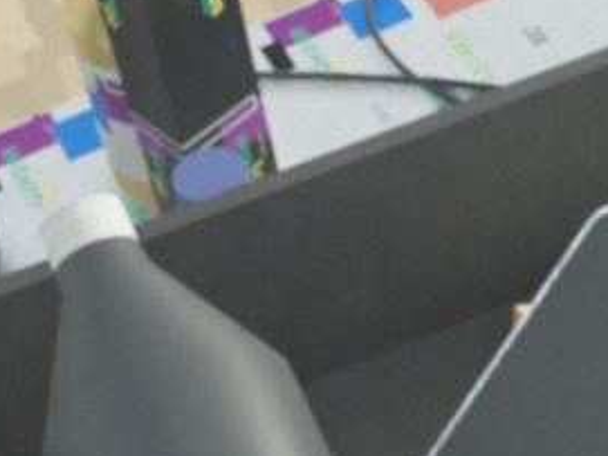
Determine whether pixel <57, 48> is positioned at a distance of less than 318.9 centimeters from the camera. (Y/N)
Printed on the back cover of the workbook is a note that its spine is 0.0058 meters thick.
Y
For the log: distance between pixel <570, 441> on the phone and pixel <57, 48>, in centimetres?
159.6
